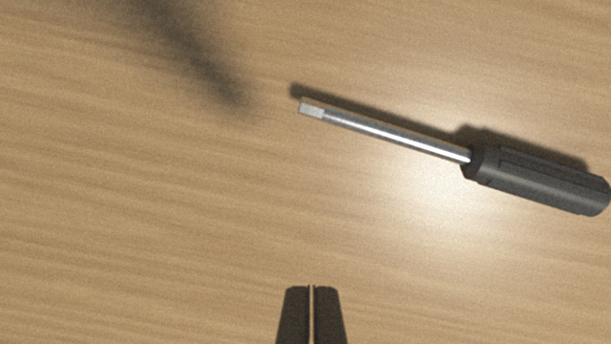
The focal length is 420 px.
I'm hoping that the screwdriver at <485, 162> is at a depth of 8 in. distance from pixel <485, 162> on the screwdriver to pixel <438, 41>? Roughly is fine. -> 2 in
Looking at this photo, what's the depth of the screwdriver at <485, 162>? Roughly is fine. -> 7 in
